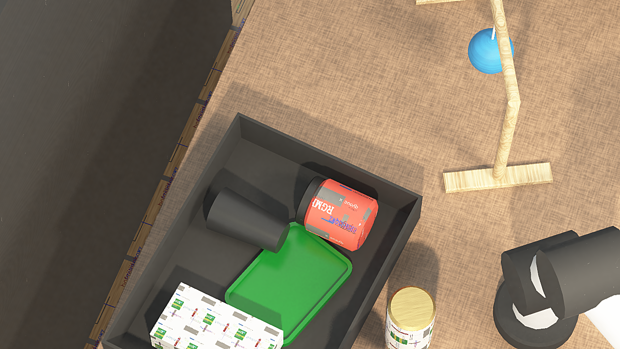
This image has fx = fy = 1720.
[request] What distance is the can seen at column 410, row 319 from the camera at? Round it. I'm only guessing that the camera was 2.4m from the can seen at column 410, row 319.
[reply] 2.3m
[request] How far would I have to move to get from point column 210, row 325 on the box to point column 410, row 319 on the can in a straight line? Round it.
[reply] 0.3m
